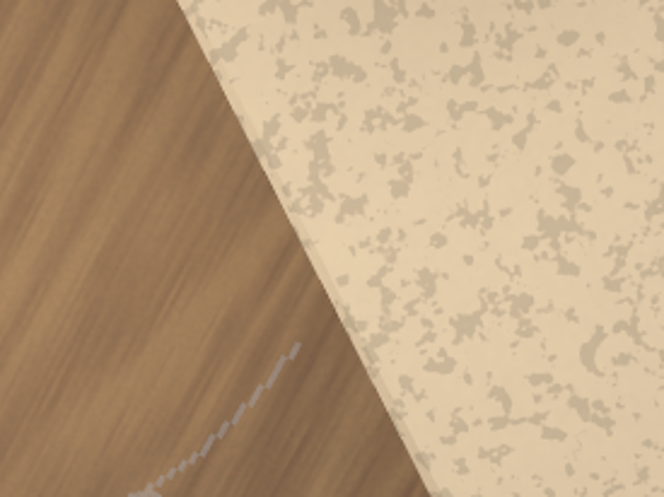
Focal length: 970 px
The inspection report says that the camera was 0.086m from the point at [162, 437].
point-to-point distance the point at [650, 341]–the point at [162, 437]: 0.048m
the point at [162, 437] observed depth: 0.086m
